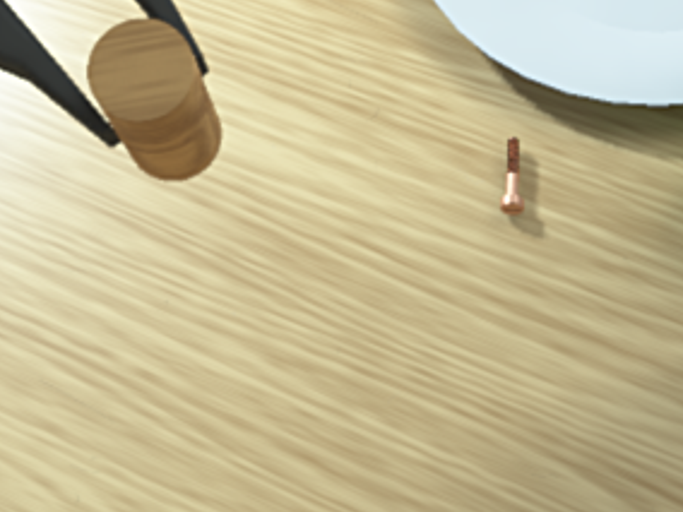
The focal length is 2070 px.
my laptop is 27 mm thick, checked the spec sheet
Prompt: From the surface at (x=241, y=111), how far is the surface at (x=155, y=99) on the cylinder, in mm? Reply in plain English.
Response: Straight-line distance, the surface at (x=155, y=99) on the cylinder to the surface at (x=241, y=111): 284 mm.

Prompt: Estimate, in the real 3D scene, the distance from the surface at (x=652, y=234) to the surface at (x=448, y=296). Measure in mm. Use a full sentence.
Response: The straight-line distance between the surface at (x=652, y=234) and the surface at (x=448, y=296) is 84 mm.

